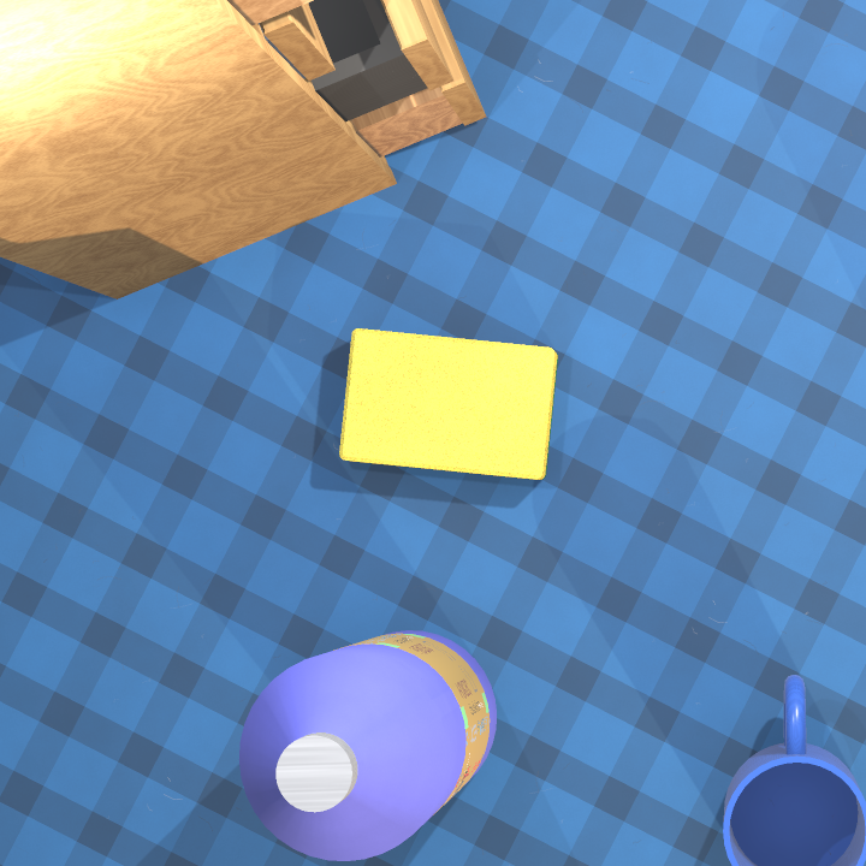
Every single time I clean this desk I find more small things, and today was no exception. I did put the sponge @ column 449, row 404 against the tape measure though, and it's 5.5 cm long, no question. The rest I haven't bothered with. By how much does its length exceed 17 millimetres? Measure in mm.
38 millimetres
